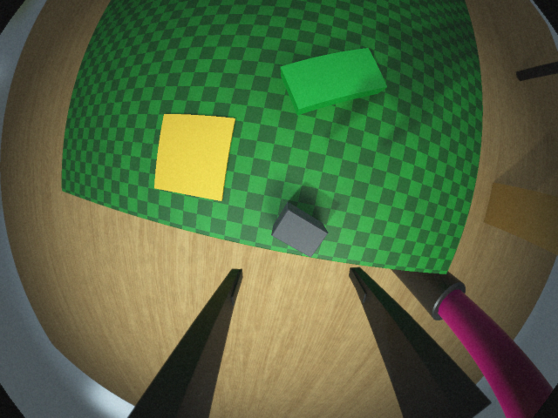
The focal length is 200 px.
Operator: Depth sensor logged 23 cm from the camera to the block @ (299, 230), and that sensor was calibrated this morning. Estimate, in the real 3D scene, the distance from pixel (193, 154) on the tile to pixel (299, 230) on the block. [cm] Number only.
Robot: 17
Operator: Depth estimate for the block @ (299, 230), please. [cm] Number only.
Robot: 23
